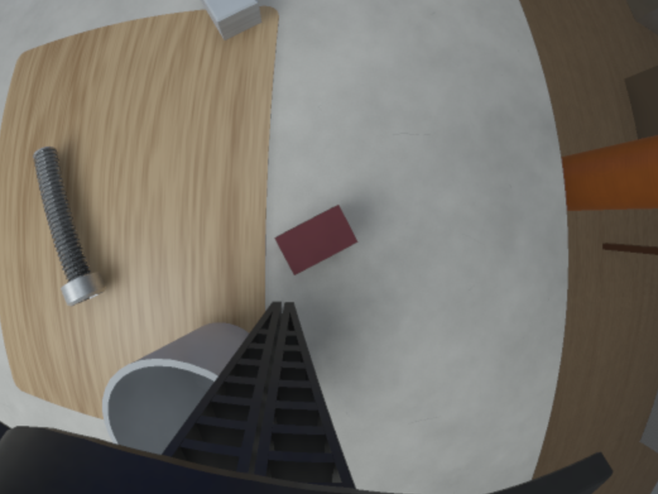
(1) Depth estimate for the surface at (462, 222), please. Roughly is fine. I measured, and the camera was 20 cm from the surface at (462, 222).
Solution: Using the given value, 20 cm.
